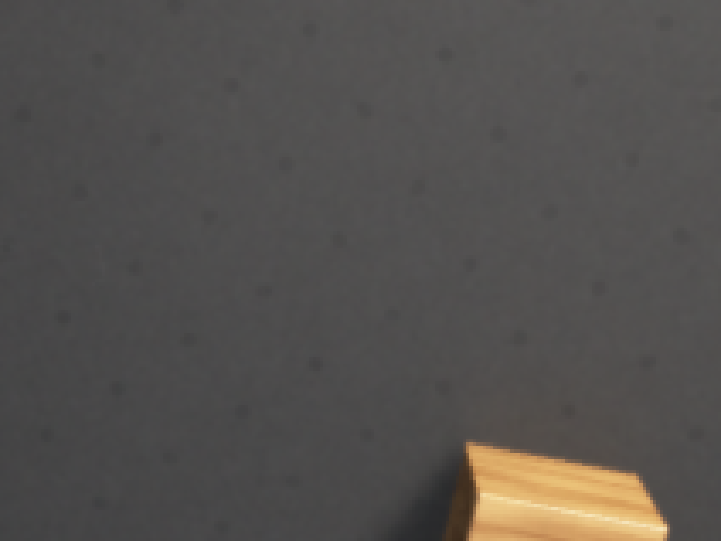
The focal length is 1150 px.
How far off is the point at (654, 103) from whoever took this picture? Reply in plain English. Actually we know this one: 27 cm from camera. That's 27 cm.
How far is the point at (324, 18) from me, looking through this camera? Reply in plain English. The depth is 26 cm.
